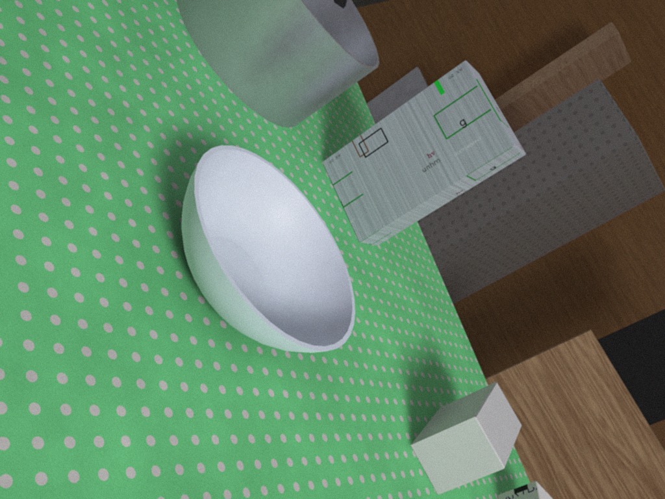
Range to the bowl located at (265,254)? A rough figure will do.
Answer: about 43 cm
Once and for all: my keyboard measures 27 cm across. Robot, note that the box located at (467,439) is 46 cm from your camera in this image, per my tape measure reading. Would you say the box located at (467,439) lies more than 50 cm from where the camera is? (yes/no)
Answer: no
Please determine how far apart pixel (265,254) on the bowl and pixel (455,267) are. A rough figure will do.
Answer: about 177 cm
